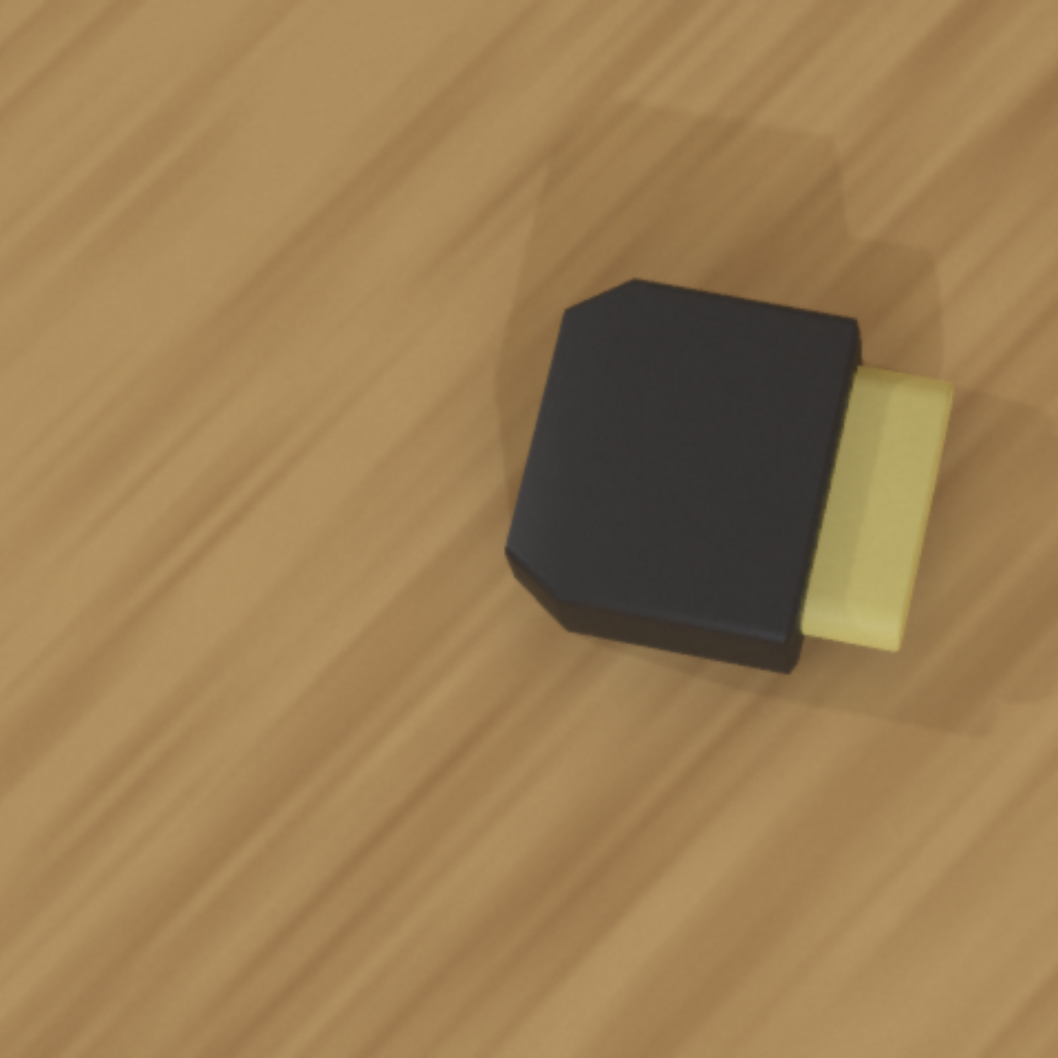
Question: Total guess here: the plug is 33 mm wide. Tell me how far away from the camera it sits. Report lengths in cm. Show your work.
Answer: Actual size: about 3.8 cm
Edge pixels: (531, 438), (927, 518)
Size in pixels = sqrt((927 - 531)^2 + (518 - 438)^2) = 404 px
Focal length: about 3260 px
Distance from the camera = focal length * actual size / size in pixels = 3260 * 3.8 / 404 = 30.7 cm
